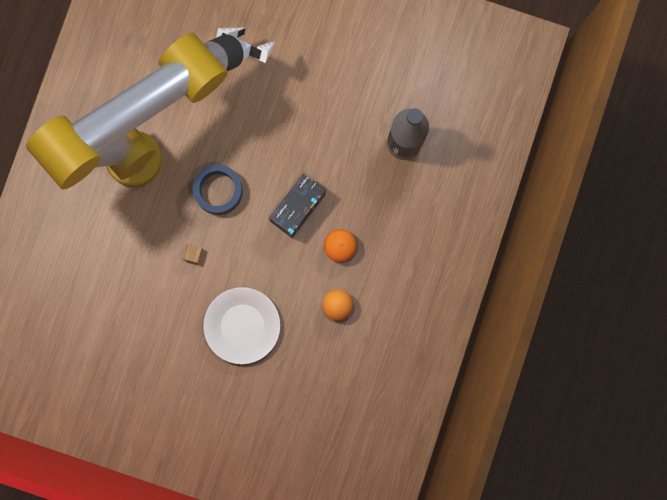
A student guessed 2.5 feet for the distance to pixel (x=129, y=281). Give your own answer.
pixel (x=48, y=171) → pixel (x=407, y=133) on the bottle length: 2.3 feet
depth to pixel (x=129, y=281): 8.6 feet
